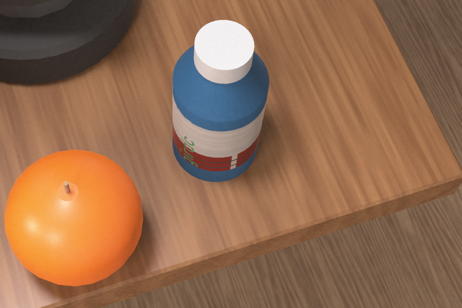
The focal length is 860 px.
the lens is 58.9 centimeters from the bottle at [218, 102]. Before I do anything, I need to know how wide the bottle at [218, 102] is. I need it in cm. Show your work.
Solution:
Depth: about 58.9 cm (from the question)
Opposite edges: (172, 100), (266, 100)
Apparent span = 266 - 172 = 94 px
Real span = depth * apparent span / focal length = 58.9 * 94 / 860 = 6.4 cm
